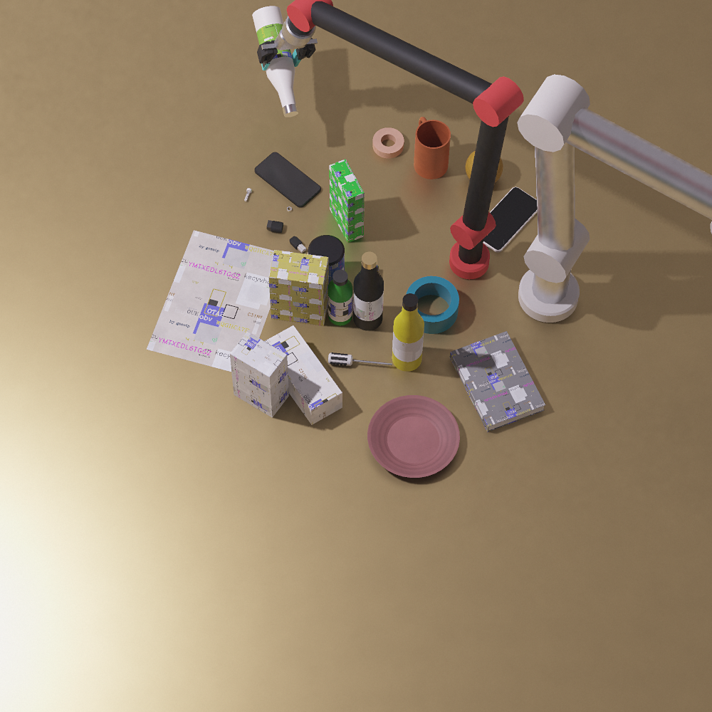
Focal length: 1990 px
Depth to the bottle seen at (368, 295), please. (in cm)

About 391 centimeters

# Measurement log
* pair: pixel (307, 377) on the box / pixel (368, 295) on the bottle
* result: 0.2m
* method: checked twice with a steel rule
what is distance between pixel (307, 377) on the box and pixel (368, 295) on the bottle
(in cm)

20 centimeters

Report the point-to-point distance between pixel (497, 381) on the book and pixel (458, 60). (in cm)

About 81 centimeters

